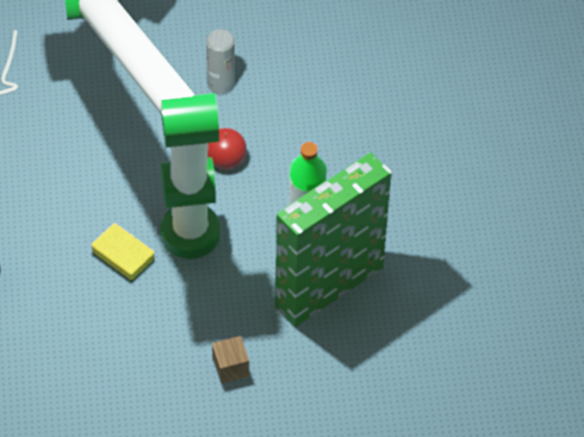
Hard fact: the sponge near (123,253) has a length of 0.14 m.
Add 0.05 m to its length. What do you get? 0.19 m
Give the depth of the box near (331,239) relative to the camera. around 5.24 m
